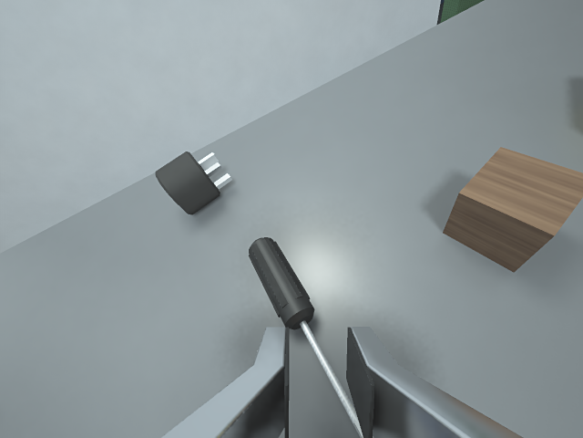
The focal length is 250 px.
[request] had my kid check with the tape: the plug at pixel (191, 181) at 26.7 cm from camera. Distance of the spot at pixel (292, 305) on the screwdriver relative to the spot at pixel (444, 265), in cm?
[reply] ~12.3 cm
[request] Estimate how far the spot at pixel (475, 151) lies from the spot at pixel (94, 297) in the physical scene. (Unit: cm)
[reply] ~42.4 cm
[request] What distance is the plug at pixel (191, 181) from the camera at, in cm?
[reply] 26.7 cm
